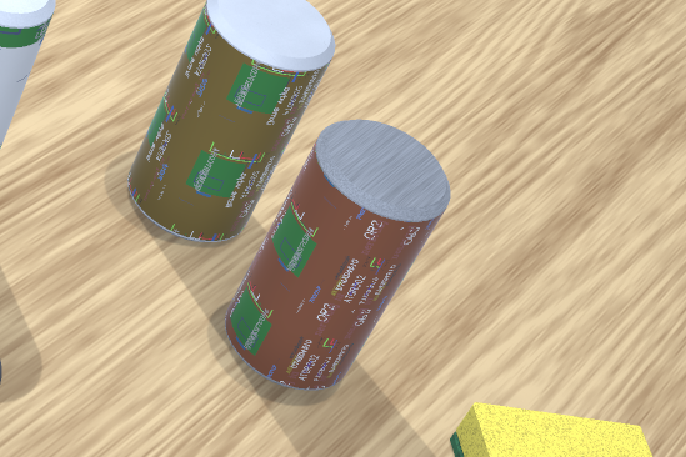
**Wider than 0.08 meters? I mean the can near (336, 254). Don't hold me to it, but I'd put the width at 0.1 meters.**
no

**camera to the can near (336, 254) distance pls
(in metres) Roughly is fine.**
0.9 meters

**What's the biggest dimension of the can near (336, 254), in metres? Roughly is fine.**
0.13 meters

